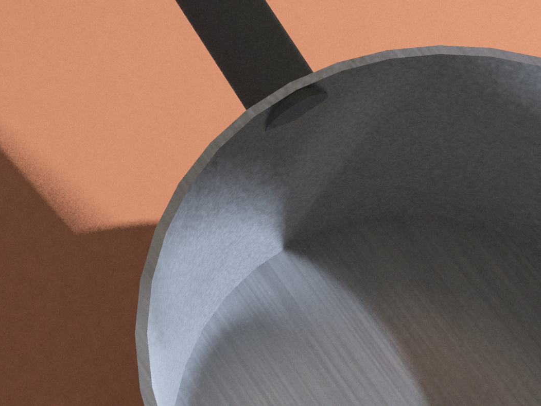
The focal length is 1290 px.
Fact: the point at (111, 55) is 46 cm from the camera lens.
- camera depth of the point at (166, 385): 36.3 cm
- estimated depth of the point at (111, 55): 46 cm
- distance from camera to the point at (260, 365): 40.1 cm
